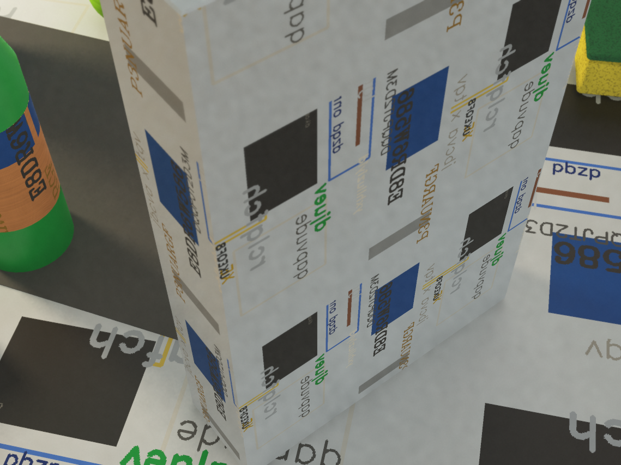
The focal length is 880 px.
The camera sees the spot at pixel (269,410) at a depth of 42.8 cm.
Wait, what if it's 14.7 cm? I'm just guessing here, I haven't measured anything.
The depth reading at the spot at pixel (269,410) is 42.8 cm.
